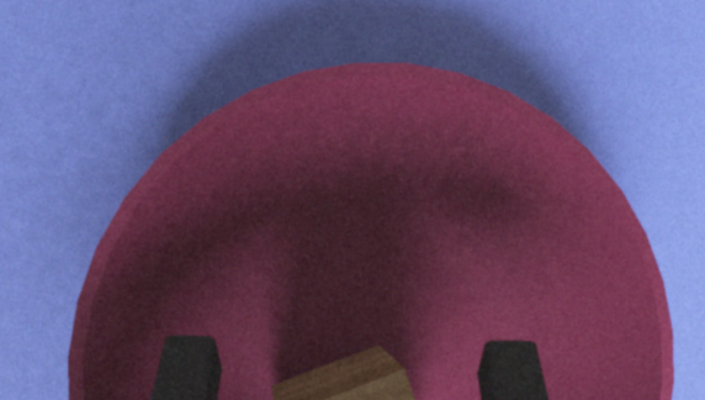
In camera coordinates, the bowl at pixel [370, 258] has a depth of 6.9 in.
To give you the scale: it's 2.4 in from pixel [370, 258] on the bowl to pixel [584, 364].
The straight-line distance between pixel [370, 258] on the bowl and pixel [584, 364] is 2.4 in.
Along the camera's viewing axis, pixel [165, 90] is 6.8 in out.
